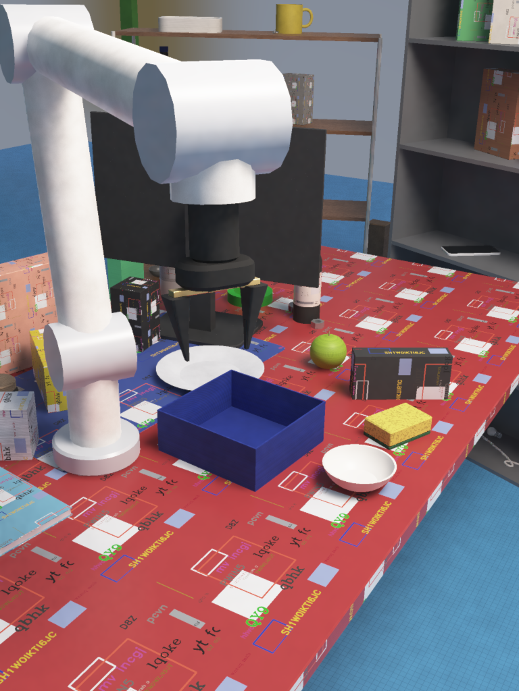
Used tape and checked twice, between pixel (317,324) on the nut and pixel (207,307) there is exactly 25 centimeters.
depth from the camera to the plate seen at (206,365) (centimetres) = 163
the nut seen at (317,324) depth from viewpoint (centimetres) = 182
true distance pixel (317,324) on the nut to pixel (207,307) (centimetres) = 25
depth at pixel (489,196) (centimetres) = 248
